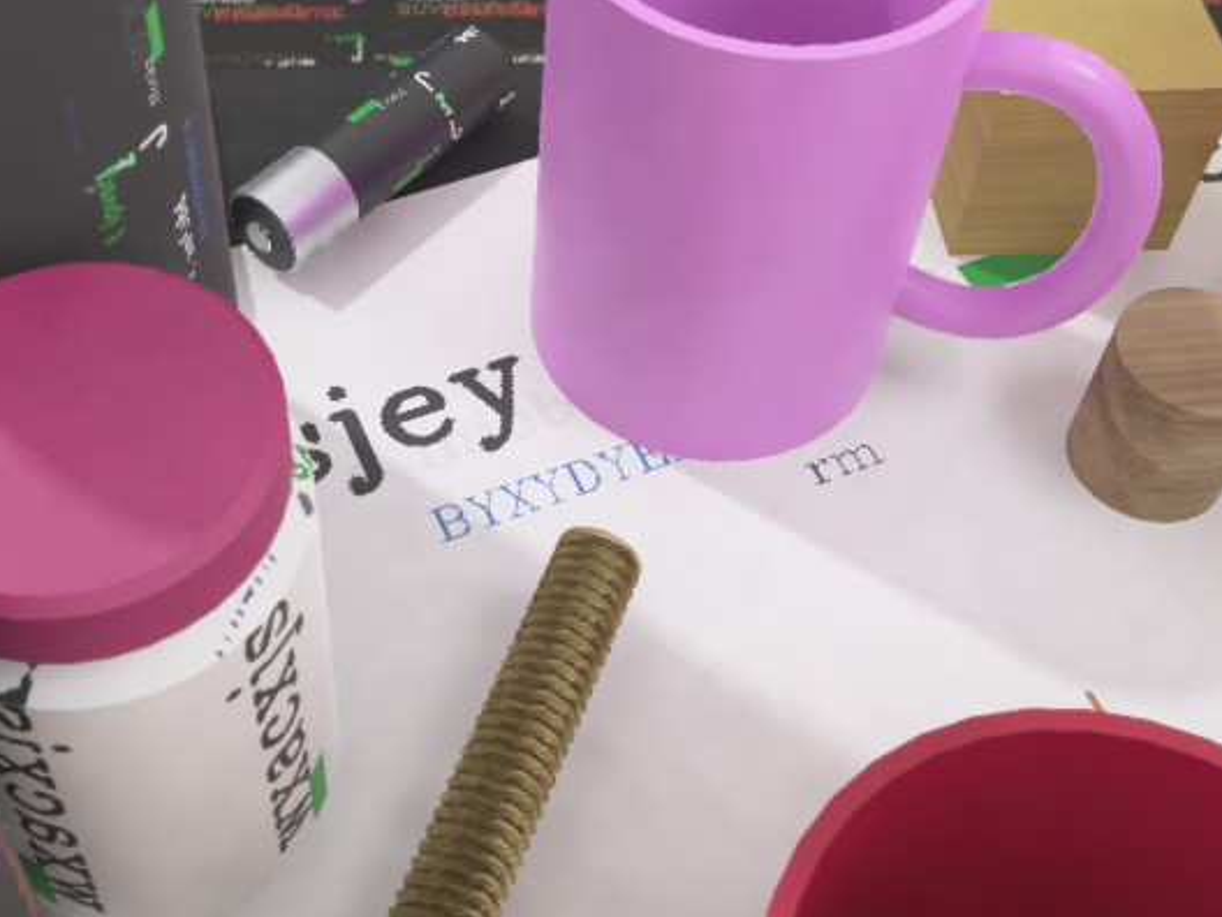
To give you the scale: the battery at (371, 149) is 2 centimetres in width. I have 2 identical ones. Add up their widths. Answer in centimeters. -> 4 centimetres
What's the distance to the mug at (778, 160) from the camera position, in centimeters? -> 28 centimetres
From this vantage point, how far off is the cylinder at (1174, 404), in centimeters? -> 31 centimetres
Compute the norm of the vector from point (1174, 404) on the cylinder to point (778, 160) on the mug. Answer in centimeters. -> 9.2 centimetres
